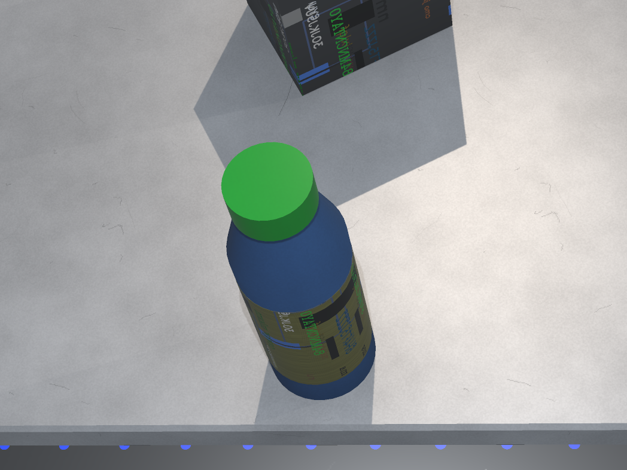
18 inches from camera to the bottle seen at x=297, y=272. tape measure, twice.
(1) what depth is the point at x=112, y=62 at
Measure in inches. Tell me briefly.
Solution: 25.3 inches from the camera.
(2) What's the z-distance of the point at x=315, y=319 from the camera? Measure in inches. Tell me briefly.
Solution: That's 18.9 inches.
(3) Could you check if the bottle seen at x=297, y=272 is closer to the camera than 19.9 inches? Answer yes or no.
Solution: Yes.
